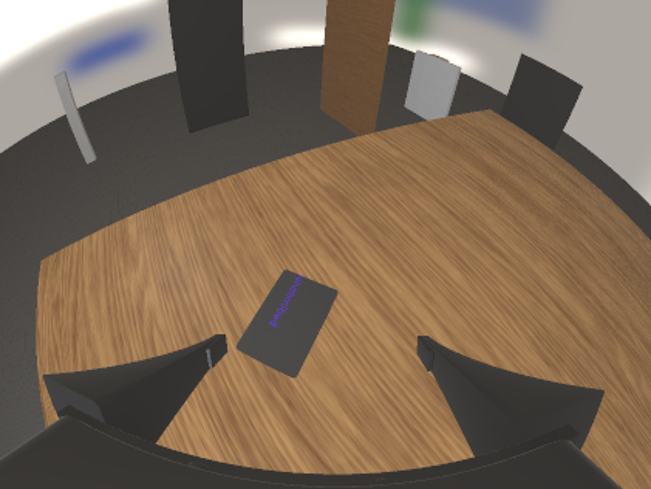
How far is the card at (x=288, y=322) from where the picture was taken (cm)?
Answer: 22.5 centimetres
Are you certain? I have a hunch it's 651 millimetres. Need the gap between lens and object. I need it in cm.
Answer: 22.5 centimetres
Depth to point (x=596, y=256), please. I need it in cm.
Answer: 27.9 centimetres
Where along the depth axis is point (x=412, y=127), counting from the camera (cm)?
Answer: 45 centimetres
